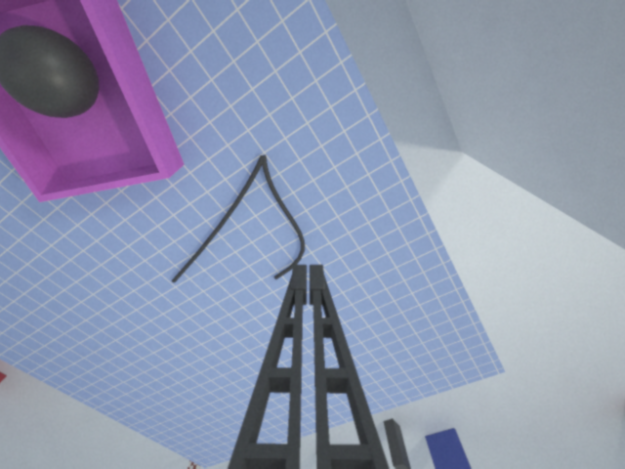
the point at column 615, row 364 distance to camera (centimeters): 185.9
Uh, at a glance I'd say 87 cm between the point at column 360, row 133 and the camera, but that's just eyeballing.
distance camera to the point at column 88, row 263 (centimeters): 37.7
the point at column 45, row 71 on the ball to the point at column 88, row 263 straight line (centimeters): 25.2
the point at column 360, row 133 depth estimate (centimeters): 30
